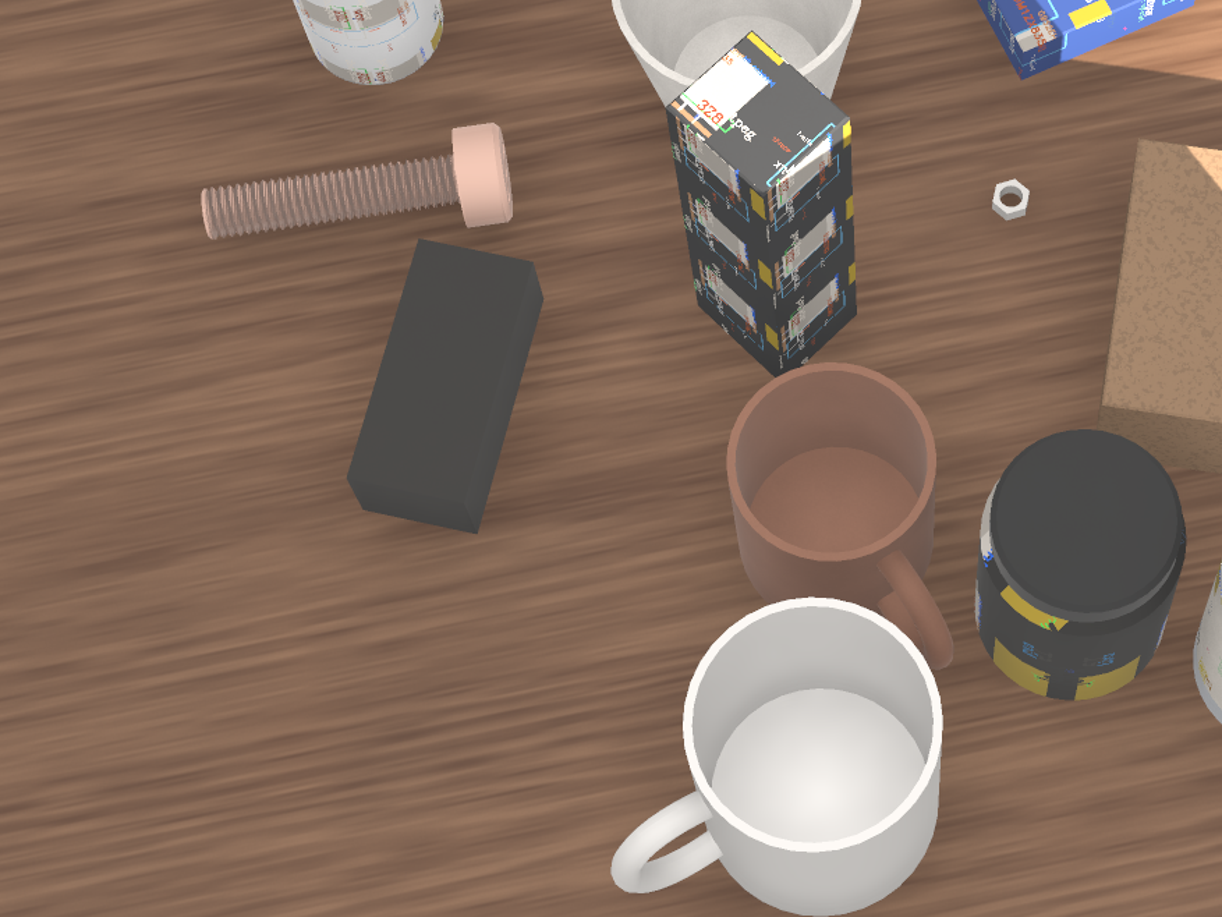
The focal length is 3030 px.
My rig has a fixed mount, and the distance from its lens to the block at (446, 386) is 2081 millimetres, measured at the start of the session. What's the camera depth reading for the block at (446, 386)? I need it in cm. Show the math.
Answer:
Distance ≈ 208.1 cm (as stated)
Answer: 208.1 cm
